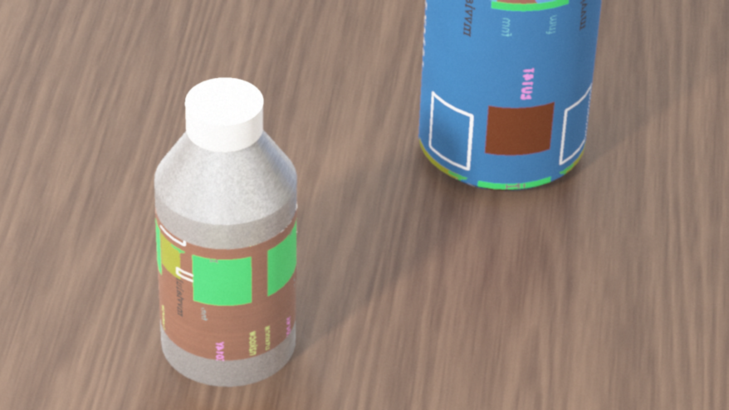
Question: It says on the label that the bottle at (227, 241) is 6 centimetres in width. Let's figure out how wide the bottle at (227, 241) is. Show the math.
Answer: Physical size ≈ 6.0 cm (given)
Answer: 6.0 cm
